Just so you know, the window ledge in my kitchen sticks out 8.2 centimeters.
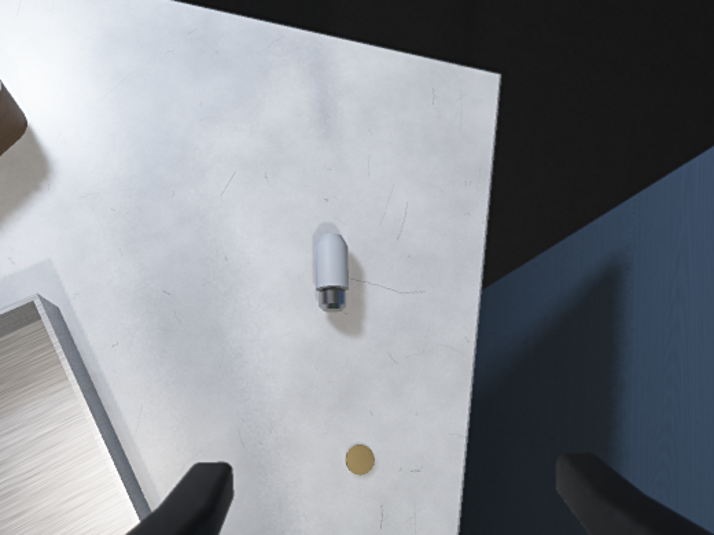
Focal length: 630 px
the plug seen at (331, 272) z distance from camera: 40.1 centimeters.
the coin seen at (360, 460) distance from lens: 39.3 centimeters.
